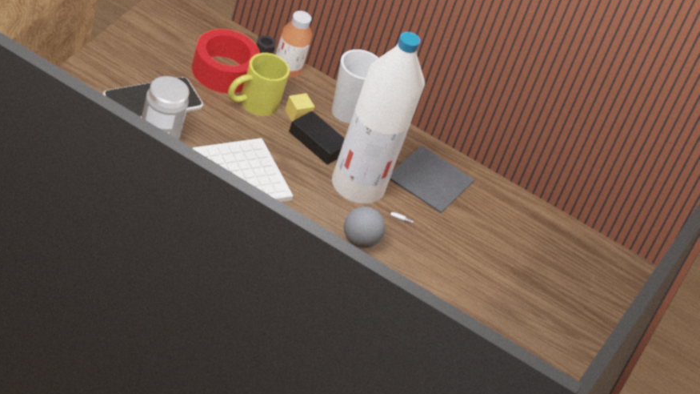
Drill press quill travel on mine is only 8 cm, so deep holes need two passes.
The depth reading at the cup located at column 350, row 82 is 296 cm.
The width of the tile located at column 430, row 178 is 11 cm.
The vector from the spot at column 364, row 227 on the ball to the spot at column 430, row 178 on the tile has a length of 23 cm.
